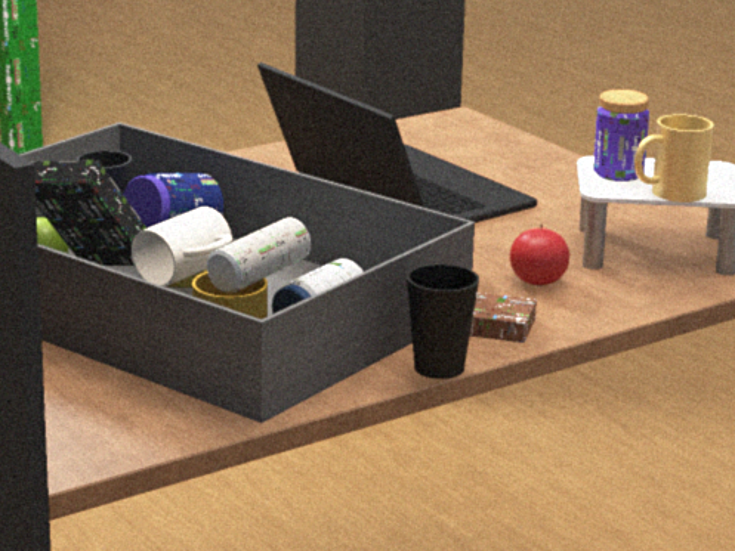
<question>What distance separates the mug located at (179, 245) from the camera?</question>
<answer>7.6ft</answer>
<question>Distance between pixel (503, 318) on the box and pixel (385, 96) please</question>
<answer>5.3ft</answer>
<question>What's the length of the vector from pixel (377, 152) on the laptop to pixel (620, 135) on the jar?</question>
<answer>1.1ft</answer>
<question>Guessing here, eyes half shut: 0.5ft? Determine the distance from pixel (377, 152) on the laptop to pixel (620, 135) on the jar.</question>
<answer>1.1ft</answer>
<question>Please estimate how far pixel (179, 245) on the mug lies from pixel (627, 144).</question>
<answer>2ft</answer>
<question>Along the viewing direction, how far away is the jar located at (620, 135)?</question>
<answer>8.3ft</answer>
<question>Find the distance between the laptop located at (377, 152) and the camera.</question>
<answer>8.6ft</answer>
